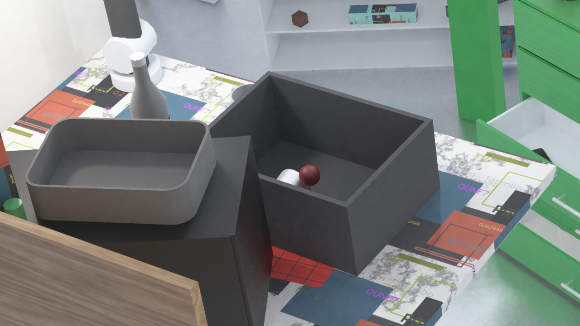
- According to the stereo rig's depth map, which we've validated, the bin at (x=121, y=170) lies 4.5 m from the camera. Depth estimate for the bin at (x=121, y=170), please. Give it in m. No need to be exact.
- 4.5 m.
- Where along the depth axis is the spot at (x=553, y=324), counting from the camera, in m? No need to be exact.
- 6.3 m.
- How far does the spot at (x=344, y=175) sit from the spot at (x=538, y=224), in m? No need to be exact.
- 1.9 m.
